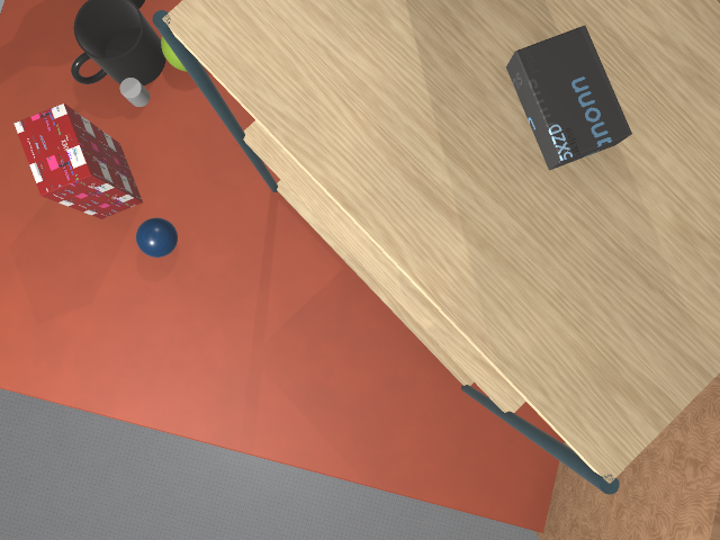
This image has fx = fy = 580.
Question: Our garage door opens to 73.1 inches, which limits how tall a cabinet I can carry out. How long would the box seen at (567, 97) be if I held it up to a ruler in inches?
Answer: ~2.8 inches

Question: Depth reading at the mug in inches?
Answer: ~33.5 inches

